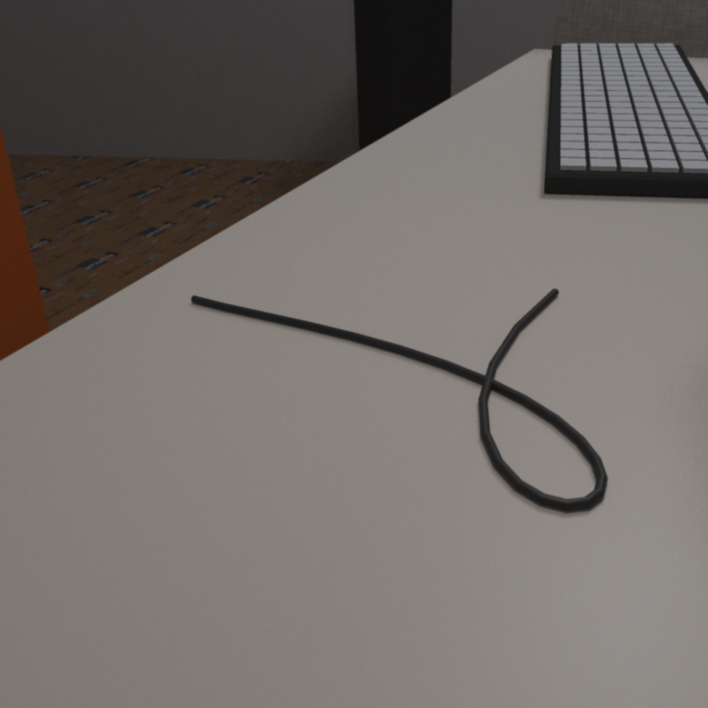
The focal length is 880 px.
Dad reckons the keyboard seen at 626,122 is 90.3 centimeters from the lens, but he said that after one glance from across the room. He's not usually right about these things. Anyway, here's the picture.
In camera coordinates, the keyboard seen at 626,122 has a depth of 64.9 centimeters.
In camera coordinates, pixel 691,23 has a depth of 100 centimeters.
